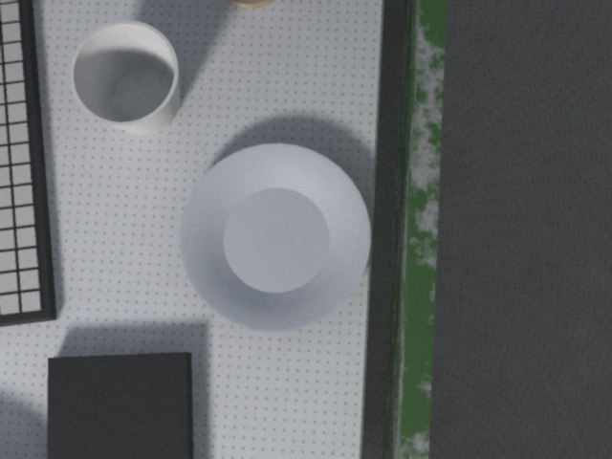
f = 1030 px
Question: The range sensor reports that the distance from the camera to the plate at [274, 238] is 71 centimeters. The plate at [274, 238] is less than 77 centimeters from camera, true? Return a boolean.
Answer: true

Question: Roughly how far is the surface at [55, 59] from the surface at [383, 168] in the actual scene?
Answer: ~59 centimeters

